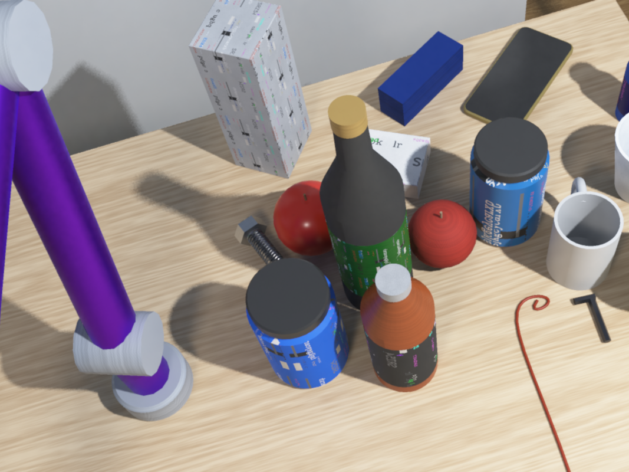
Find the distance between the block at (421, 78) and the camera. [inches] 39.5
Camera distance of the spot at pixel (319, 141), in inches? 40.7
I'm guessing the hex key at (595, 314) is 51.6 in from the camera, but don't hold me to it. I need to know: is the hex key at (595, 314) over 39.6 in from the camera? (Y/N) N.
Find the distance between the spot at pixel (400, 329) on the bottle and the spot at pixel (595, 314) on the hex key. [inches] 9.6
